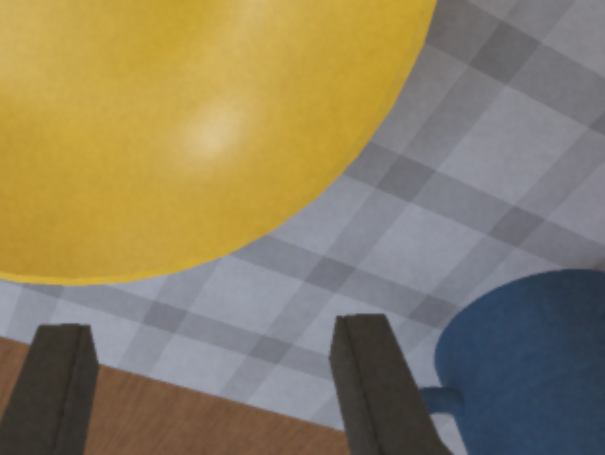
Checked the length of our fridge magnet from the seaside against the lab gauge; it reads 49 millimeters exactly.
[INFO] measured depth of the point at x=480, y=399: 213 millimeters
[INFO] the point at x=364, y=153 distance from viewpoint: 181 millimeters
